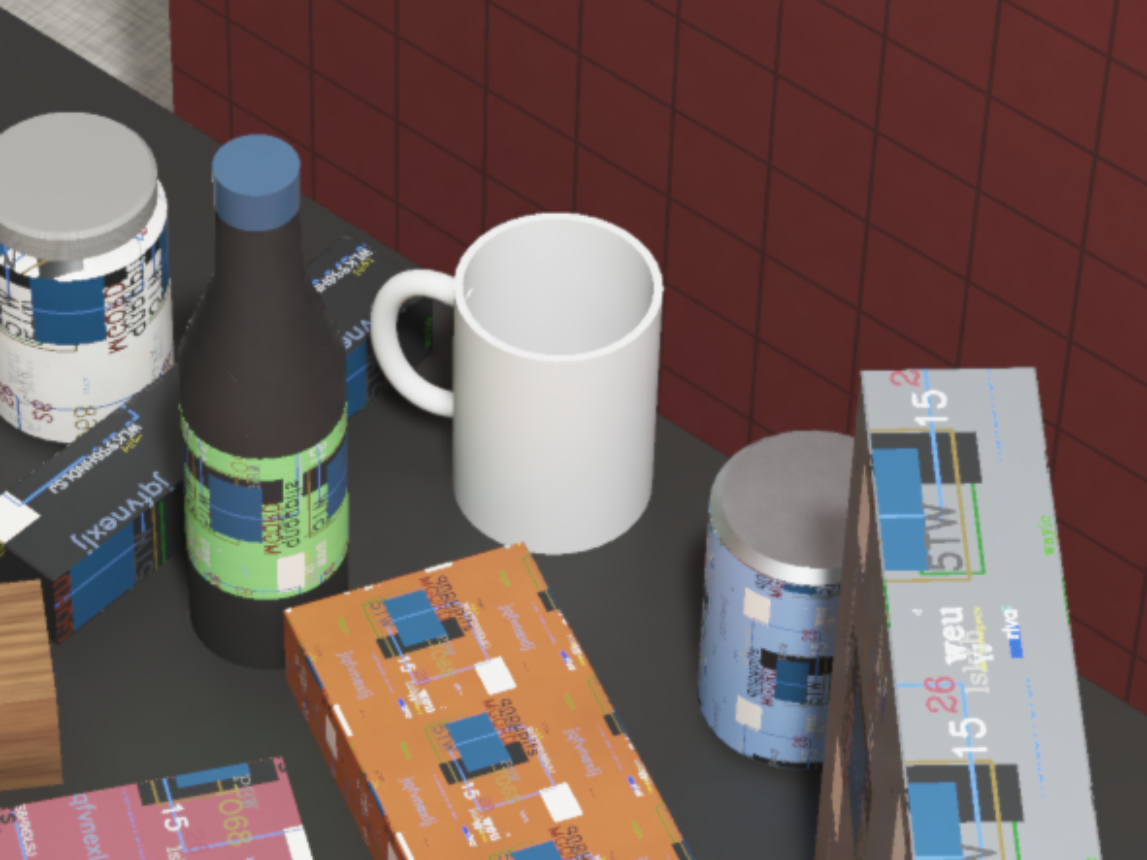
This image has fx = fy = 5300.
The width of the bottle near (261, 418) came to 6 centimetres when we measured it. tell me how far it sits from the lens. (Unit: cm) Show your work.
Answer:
True size = 6.0 cm (as stated)
Edges: (181, 403), (346, 400)
Size in the image = √((346 − 181)² + (403 − 400)²) = 165 px
Depth = focal length × true size ÷ size in the image = 5300 × 6.0 ÷ 165 = 192.7 cm
